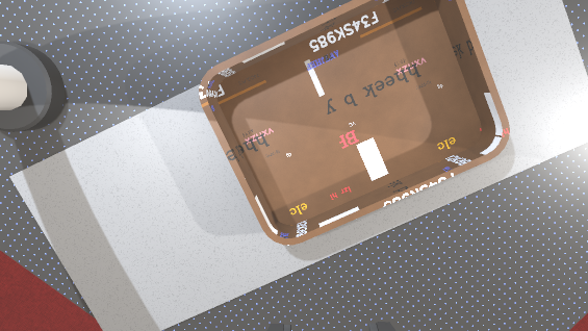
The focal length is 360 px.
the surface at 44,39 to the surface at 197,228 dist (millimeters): 254
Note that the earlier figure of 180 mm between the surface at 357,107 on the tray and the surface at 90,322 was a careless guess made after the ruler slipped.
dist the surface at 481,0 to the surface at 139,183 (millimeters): 410
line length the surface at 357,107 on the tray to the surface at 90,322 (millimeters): 1278
